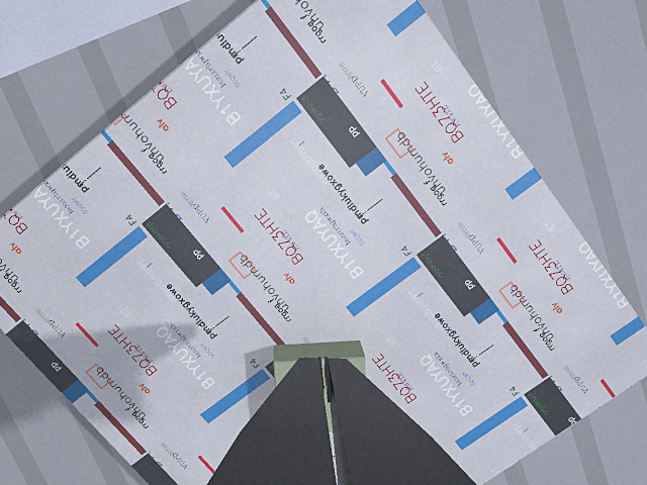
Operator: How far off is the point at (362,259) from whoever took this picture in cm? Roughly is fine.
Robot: 24 cm
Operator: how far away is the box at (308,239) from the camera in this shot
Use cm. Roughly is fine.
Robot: 23 cm
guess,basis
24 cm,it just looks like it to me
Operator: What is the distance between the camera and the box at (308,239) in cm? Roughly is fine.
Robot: 23 cm
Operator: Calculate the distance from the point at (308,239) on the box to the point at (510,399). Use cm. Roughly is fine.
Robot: 11 cm
